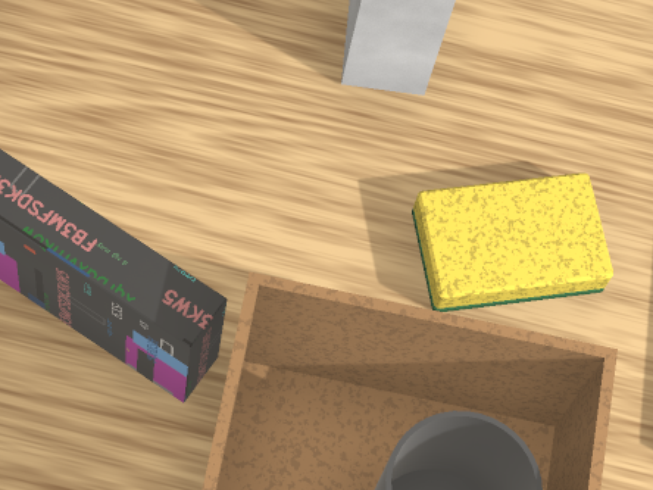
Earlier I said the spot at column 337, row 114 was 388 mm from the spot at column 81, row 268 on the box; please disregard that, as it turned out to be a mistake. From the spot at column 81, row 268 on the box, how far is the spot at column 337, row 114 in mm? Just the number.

233

